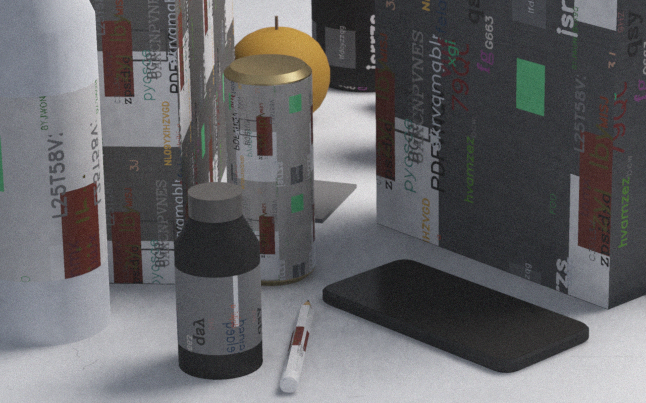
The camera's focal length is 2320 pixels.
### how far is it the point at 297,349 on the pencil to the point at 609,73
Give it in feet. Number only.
0.8

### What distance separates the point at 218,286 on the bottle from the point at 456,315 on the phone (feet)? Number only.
0.5

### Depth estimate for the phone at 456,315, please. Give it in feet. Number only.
4.4

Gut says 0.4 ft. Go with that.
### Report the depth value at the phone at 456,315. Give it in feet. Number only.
4.4

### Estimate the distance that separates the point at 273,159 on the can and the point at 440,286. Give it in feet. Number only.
0.4

